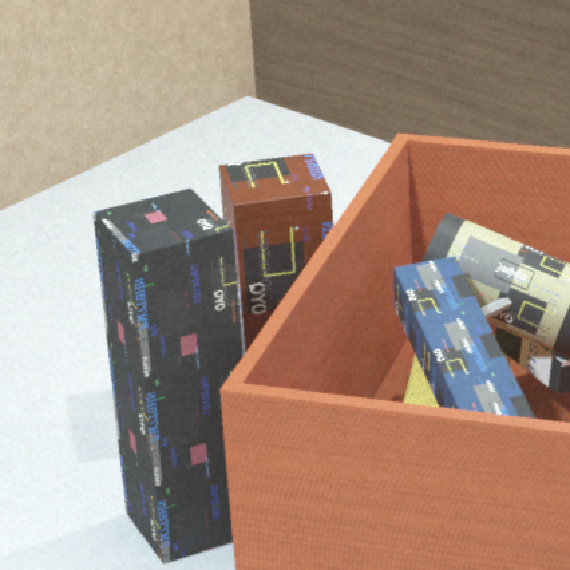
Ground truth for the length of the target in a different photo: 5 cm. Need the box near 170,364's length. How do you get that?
Depth ≈ 155.4 cm
Opposite edges: (159, 196), (199, 552)
Apparent span = √((199 - 159)² + (552 - 196)²) = 358 px
Focal length ≈ 2270 px
Actual span = depth × apparent span / focal length = 155.4 × 358 / 2270 = 24.5 cm
